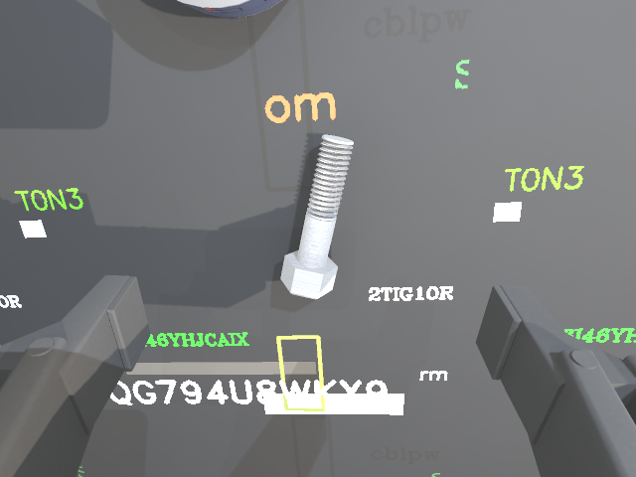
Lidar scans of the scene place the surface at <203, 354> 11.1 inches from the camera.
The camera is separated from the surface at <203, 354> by 11.1 inches.
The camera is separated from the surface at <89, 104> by 8.8 inches.
